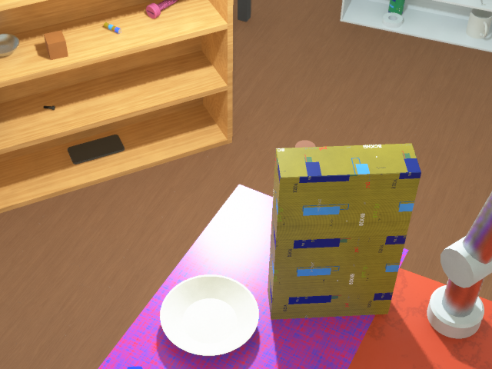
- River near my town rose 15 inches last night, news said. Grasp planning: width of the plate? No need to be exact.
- 6 inches
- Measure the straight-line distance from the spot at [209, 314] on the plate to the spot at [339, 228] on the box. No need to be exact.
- 11 inches
